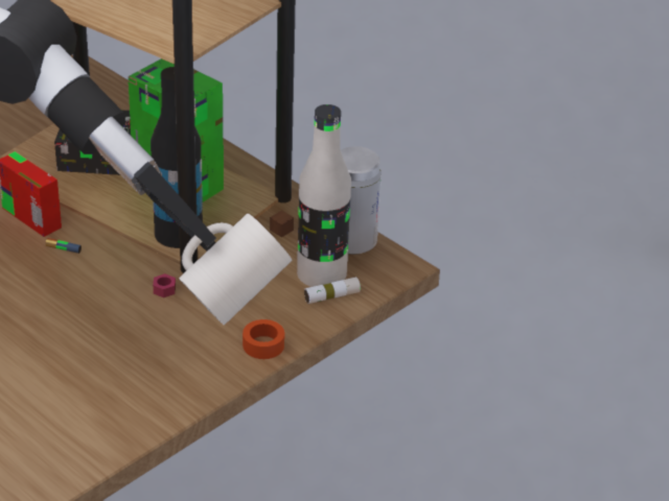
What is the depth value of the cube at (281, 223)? Somewhere near 1.98 metres.
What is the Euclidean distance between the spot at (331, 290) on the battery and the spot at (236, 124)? My estimate is 1.93 metres.
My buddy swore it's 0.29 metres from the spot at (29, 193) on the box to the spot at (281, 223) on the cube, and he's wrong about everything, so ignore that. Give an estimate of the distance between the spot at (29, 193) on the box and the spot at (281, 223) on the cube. The distance is about 0.31 metres.
